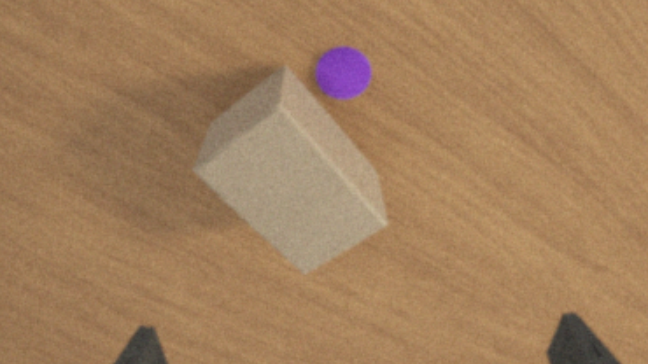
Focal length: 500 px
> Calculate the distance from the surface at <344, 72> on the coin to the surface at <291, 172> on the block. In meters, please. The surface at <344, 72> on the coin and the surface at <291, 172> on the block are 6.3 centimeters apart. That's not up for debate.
0.063 meters
